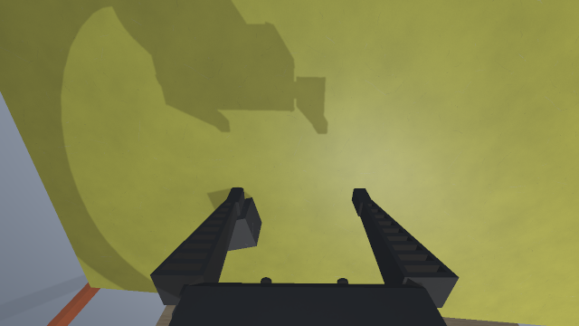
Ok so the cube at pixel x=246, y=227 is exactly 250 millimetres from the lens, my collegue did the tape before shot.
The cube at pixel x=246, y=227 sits 250 millimetres from the camera.
